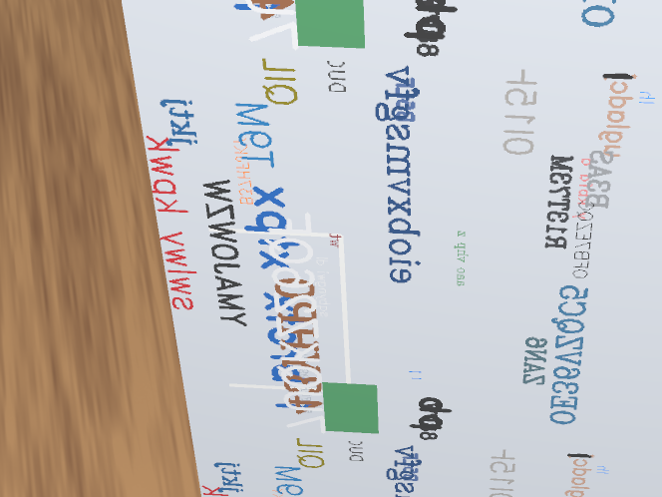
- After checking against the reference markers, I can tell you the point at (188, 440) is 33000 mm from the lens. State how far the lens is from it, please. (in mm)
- Roughly 493 mm. The 33000 mm figure must have the wrong number or unit.
